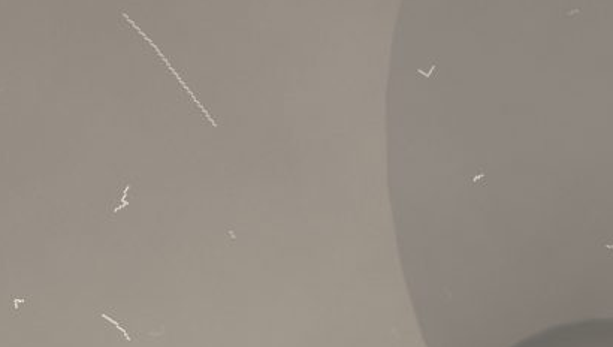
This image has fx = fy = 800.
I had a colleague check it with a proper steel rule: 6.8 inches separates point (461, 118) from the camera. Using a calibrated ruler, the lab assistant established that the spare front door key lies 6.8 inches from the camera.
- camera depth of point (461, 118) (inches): 6.8
